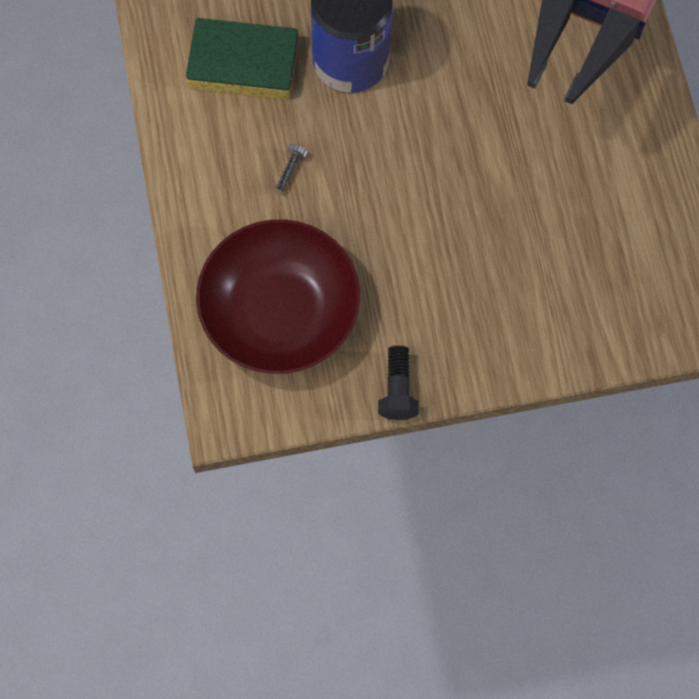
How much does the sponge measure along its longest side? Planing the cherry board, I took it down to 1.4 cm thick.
10 cm
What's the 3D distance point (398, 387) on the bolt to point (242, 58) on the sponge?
36 cm
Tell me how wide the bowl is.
15 cm
